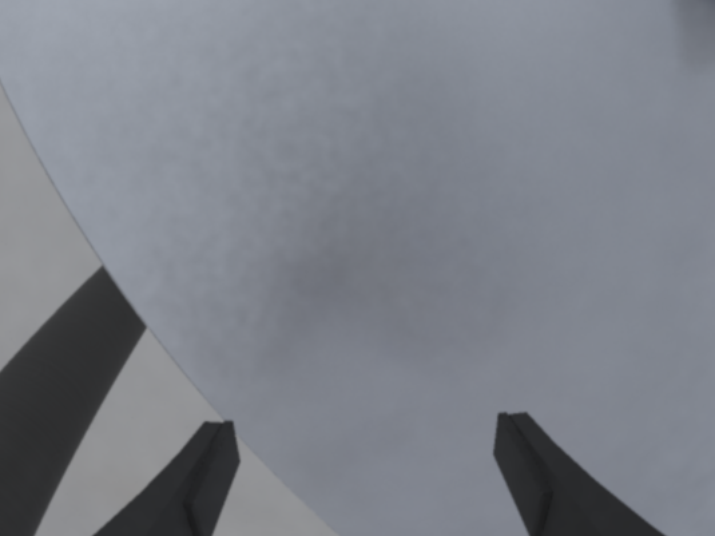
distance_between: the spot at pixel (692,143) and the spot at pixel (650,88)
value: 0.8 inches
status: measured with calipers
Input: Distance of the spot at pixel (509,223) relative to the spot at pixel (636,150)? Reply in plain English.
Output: It comes to 1.4 inches.
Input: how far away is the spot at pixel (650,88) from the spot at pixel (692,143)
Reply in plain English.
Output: 0.8 inches
